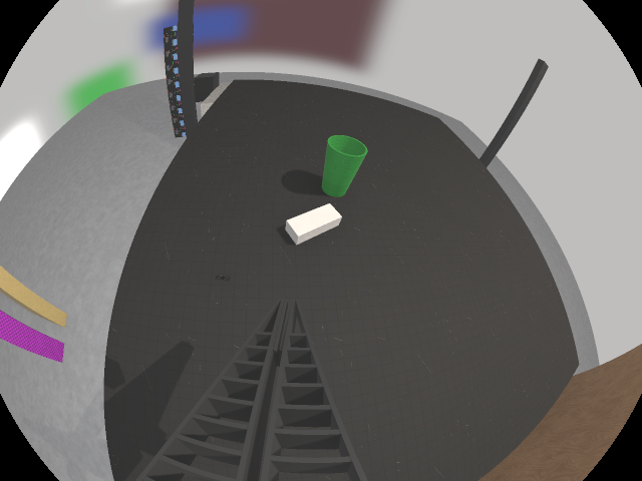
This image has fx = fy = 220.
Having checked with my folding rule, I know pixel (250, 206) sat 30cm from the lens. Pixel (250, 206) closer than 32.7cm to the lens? Yes
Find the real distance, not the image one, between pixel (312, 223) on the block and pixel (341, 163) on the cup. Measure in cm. Approx. 9.2cm
